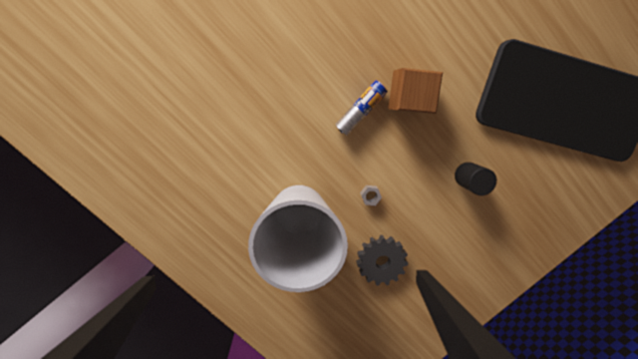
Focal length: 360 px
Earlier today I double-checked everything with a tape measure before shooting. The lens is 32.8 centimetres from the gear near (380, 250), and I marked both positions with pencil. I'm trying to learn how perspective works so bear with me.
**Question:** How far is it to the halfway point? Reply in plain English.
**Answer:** That would be 16.4 centimetres.

